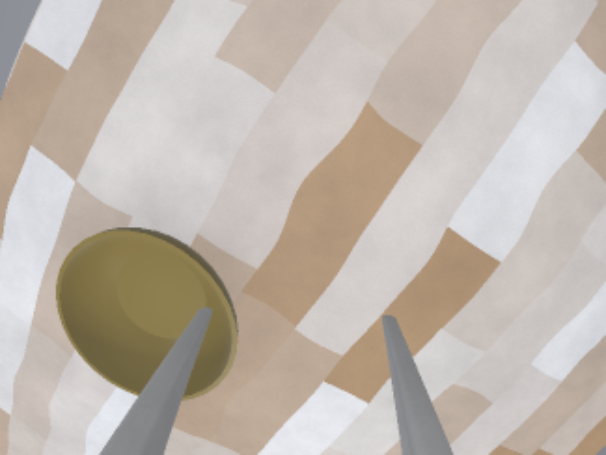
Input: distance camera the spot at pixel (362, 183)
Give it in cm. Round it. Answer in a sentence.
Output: I'd estimate 23 cm.
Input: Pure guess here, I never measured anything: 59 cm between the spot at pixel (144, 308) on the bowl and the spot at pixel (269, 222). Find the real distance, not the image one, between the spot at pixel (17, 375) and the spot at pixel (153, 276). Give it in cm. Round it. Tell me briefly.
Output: Roughly 19 cm in a straight line.
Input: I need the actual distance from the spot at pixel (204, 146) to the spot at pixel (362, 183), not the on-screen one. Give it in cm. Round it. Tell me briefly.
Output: About 9 cm.
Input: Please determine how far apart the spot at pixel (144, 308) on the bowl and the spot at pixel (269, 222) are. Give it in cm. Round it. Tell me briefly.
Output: About 10 cm apart.
